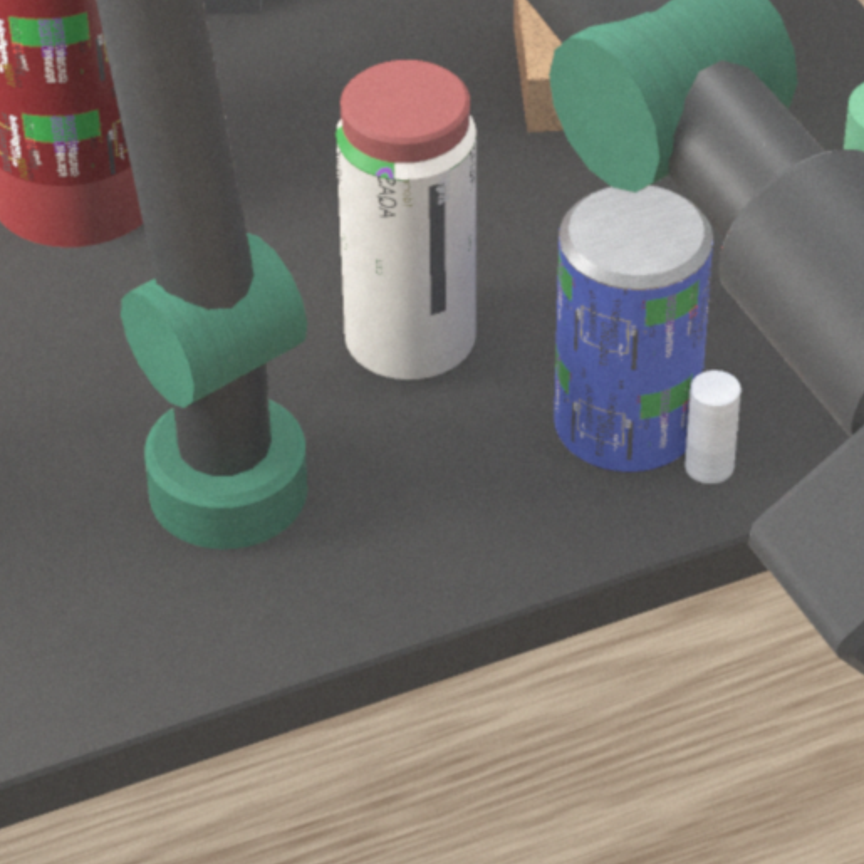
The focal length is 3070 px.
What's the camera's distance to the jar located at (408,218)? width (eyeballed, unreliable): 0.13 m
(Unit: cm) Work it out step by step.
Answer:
True size ≈ 6.0 cm
Edge pixels: (341, 219), (475, 219)
Size in the image = 475 - 341 = 134 px
Distance = focal length · true size / size in the image = 3070 · 6.0 / 134 = 137.5 cm
